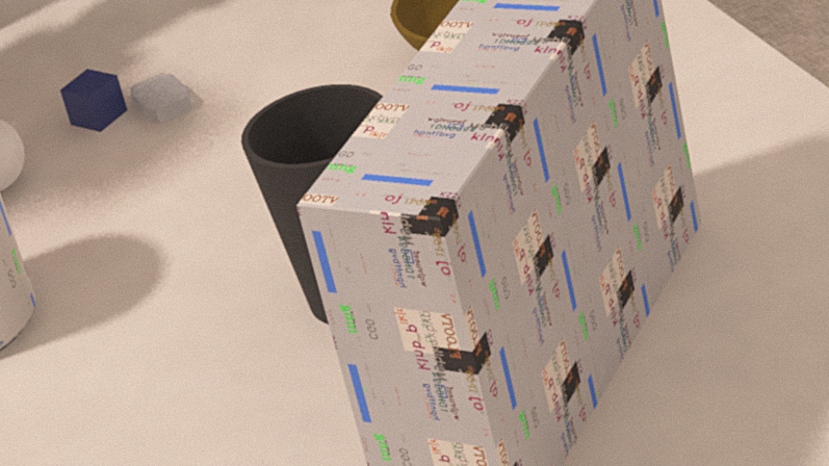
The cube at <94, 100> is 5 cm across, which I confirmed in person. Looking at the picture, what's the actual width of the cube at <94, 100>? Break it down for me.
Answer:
Actual size = 5.0 cm (as stated)
There's nothing to calculate: the width is 5.0 cm.
